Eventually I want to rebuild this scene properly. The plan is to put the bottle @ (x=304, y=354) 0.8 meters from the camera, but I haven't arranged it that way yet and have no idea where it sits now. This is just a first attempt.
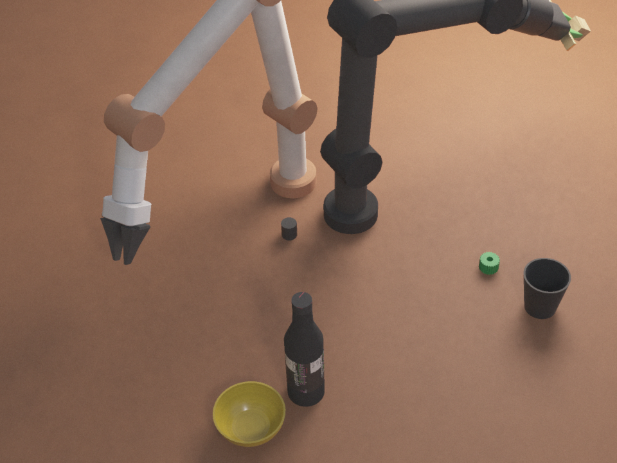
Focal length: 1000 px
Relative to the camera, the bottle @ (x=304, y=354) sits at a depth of 1.5 meters.
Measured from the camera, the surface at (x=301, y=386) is 1.56 meters away.
